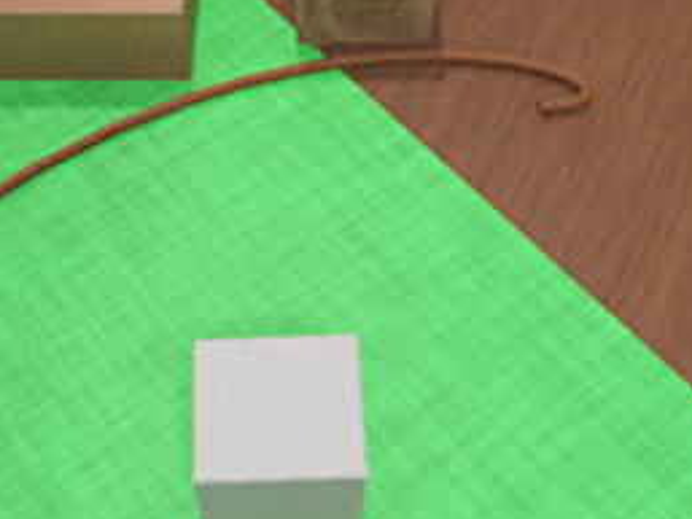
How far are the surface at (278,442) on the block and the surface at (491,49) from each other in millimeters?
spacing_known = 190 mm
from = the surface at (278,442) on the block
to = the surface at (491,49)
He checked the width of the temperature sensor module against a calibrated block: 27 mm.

190 mm.

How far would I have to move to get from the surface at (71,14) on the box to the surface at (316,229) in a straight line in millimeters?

Approximately 104 mm.

